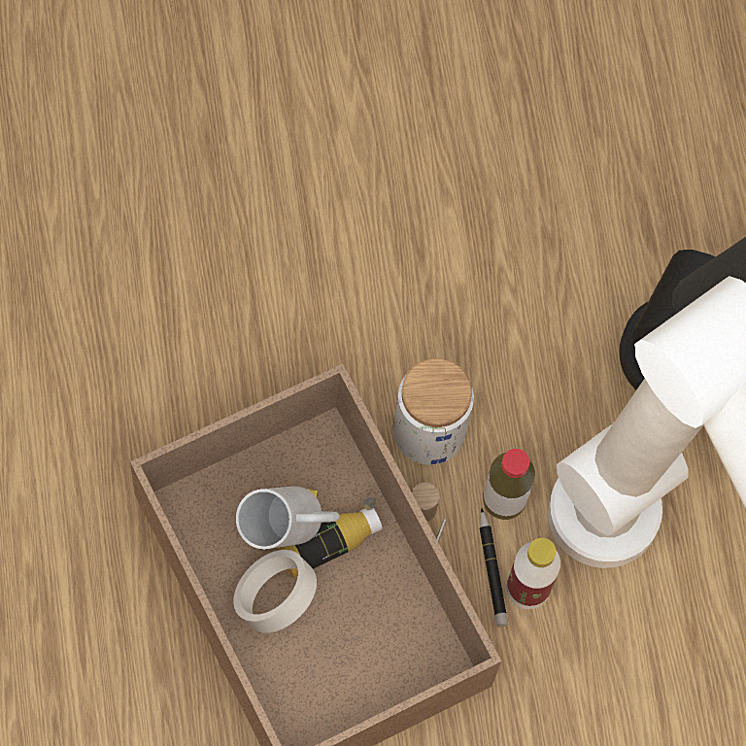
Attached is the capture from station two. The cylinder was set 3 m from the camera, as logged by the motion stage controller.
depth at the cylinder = 3 m
